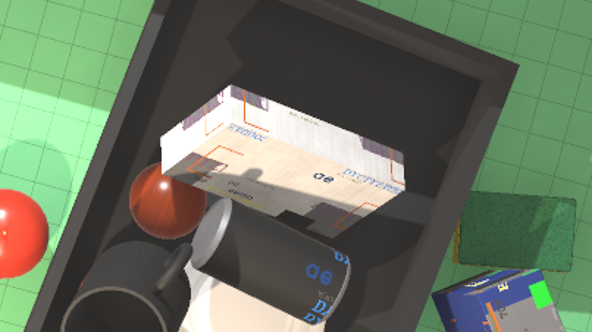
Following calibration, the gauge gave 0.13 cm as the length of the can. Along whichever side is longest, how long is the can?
0.13 cm can't be right. It looks like about 0.13 metres.

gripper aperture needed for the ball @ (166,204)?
Approximately 0.06 metres.

